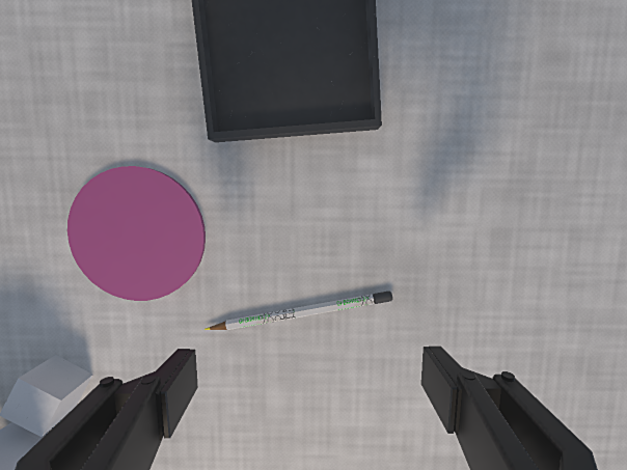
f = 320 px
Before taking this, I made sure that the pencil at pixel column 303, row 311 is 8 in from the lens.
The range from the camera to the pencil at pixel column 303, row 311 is 8 in.
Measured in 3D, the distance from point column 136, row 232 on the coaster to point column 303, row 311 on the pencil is 4 in.
